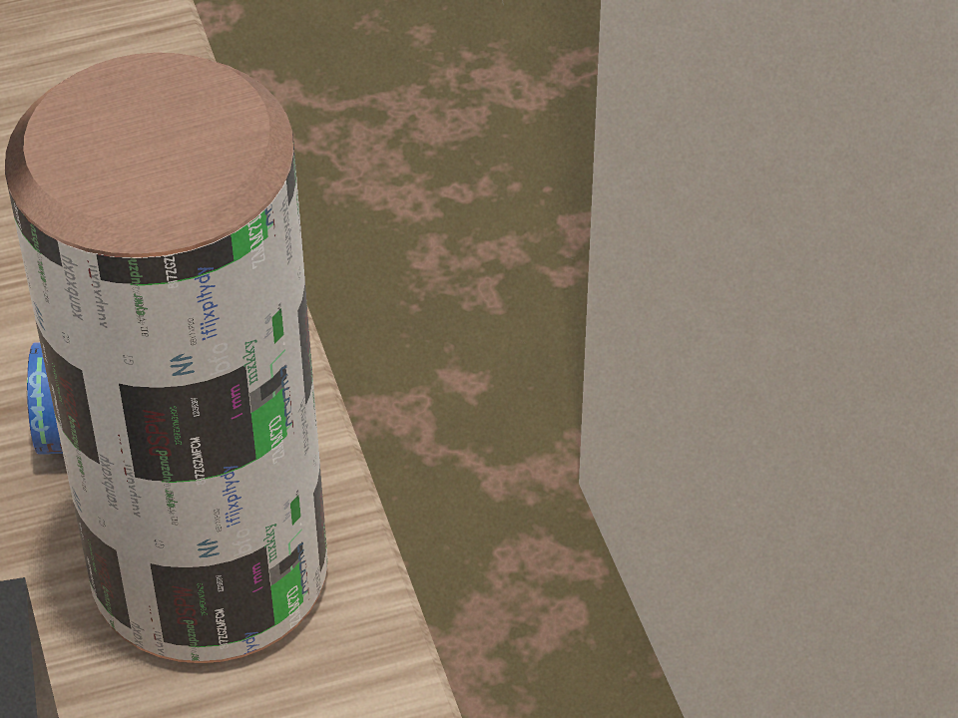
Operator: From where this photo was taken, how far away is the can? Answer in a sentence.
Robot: That's 439 millimetres.
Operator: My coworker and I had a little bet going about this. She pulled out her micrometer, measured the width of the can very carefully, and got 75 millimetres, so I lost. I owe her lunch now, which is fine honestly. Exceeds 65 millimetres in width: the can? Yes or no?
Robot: yes
